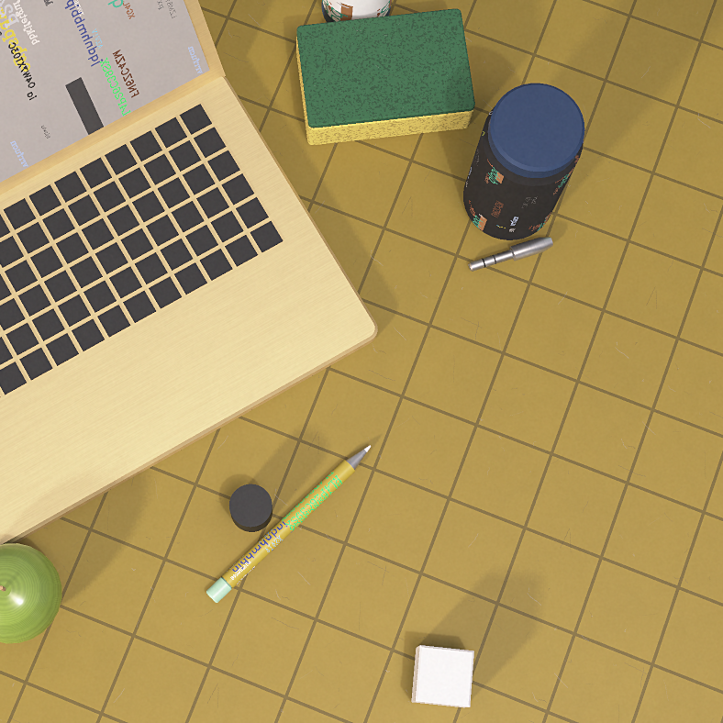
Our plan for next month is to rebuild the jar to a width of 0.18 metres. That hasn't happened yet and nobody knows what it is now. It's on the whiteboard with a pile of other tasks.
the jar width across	0.06 metres
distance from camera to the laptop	1.03 metres
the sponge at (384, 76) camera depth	1.03 metres
